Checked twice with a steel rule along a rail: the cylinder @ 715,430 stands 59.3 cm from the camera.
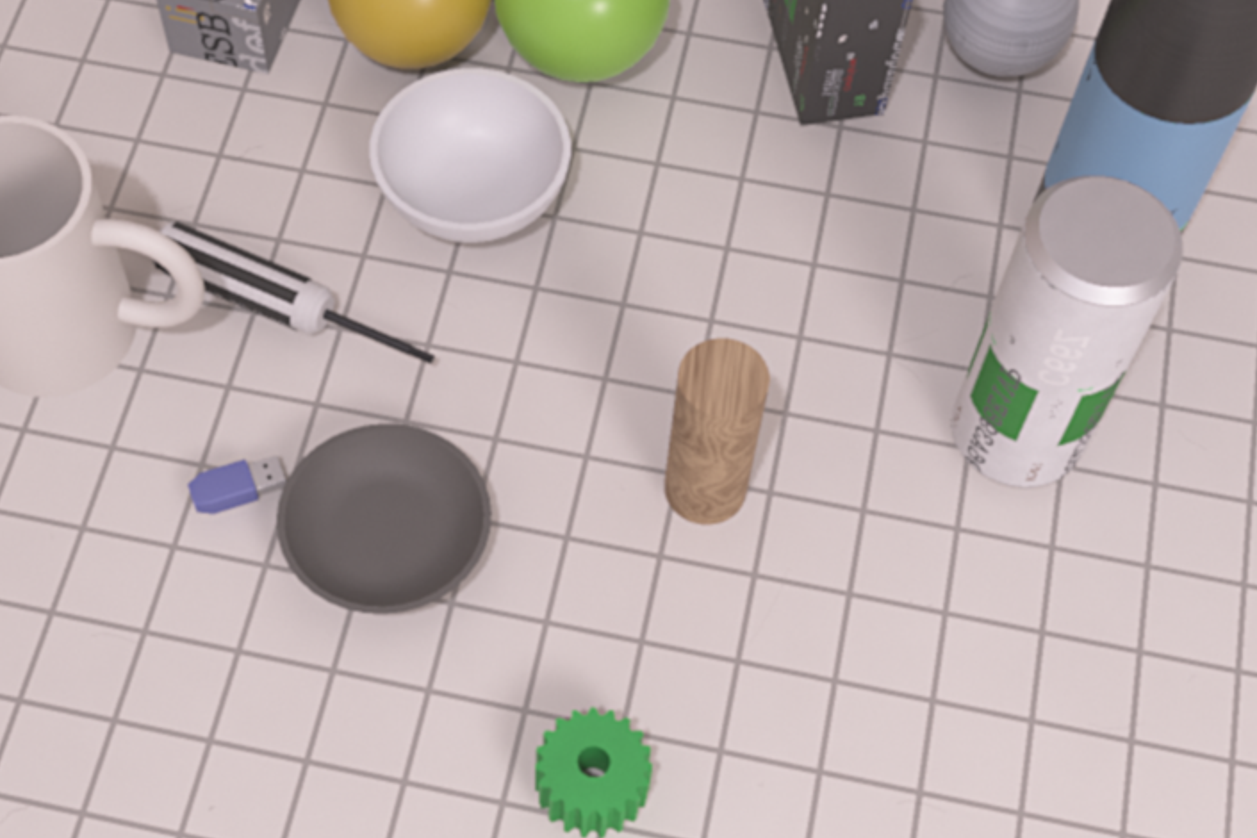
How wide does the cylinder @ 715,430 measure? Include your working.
Distance from the camera ≈ 59.3 cm, as given
Opposite edges: (670, 425), (757, 437)
Span in pixels = √((757 - 670)² + (437 - 425)²) = 88 px
Focal length ≈ 1920 px
Real span = distance from the camera × span in pixels / focal length = 59.3 × 88 / 1920 = 2.7 cm
